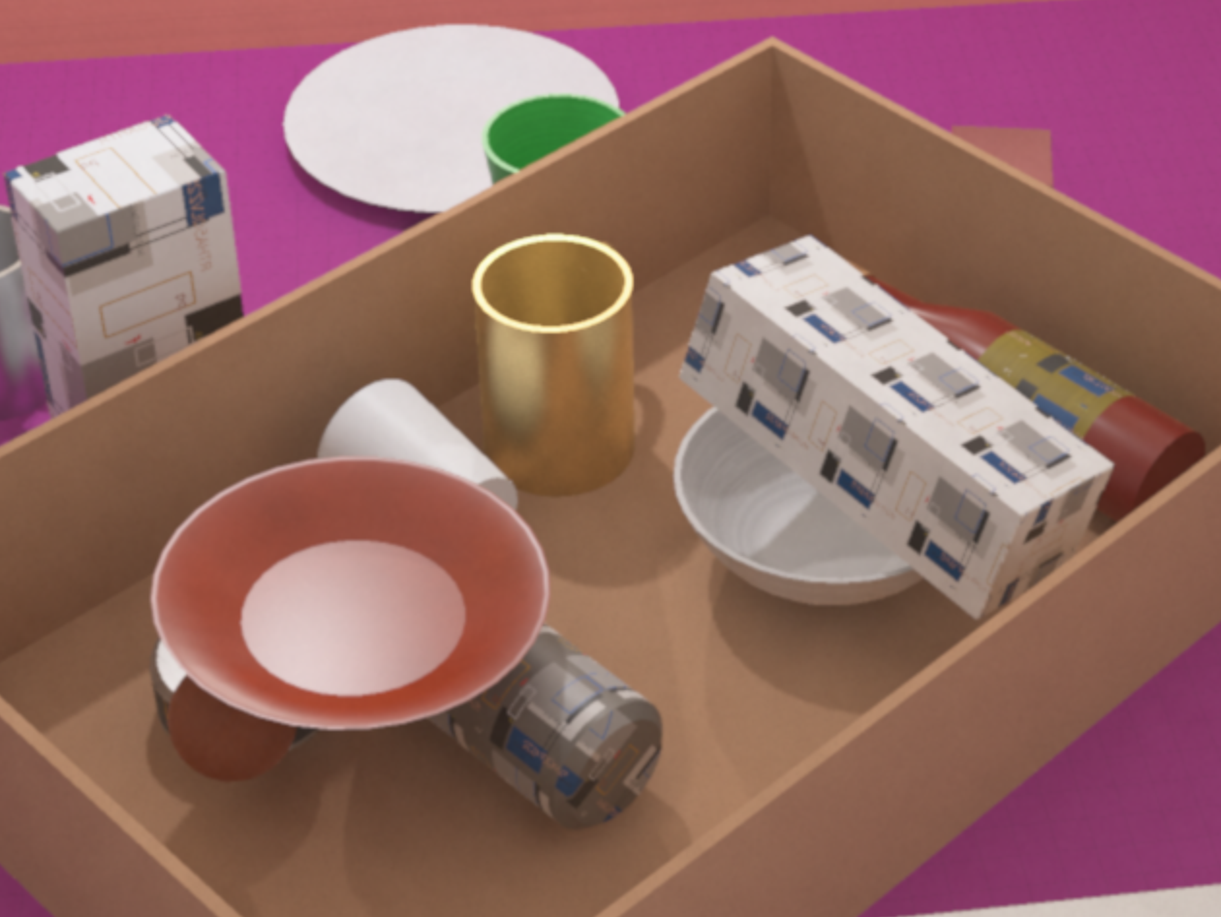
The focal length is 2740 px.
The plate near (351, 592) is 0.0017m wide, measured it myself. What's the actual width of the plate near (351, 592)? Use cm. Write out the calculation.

0.0017m can't be right, so I'll go by the picture.
Distance from the camera ≈ 121.6 cm
Edges: (152, 593), (549, 593)
Span in pixels = 549 - 152 = 397 px
Actual span = distance from the camera * span in pixels / focal length = 121.6 * 397 / 2740 = 17.6 cm
